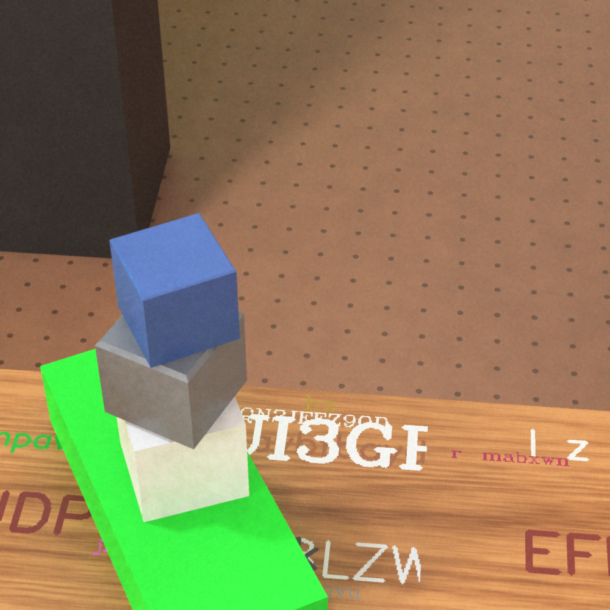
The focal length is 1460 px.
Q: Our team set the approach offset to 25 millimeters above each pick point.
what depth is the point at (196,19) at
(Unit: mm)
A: 2390 millimeters.
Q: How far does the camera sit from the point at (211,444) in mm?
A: 433 millimeters.
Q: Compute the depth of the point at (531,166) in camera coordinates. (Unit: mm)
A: 2112 millimeters.
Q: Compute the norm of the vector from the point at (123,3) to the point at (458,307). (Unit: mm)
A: 574 millimeters.
